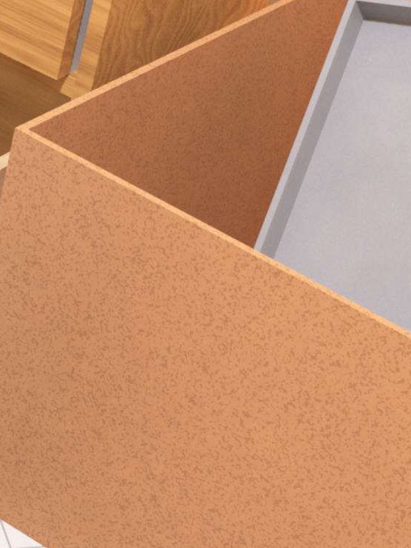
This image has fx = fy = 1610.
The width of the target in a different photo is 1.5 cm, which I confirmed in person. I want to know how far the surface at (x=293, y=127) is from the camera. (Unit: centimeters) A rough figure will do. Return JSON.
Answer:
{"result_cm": 108}
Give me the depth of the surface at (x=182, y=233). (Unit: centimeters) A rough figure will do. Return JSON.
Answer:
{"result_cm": 72}
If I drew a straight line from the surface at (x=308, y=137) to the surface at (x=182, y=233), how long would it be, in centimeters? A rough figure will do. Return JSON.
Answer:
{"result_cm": 13}
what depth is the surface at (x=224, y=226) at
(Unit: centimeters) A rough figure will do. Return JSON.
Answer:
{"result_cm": 105}
